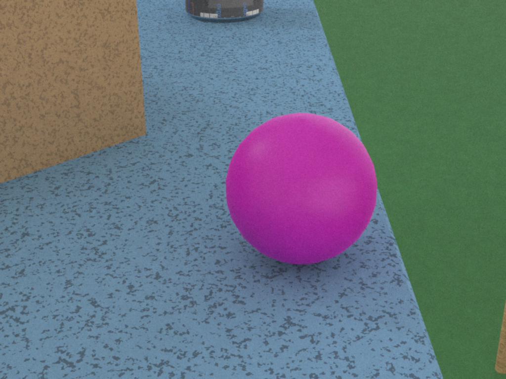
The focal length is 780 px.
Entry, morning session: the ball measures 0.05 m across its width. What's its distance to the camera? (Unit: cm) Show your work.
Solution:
Actual size ≈ 5.0 cm (your figure)
Edge pixels: (236, 227), (366, 149)
Apparent size = √((366 − 236)² + (227 − 149)²) = 152 px
Depth = focal length × actual size ÷ apparent size = 780 × 5.0 ÷ 152 = 25.7 cm
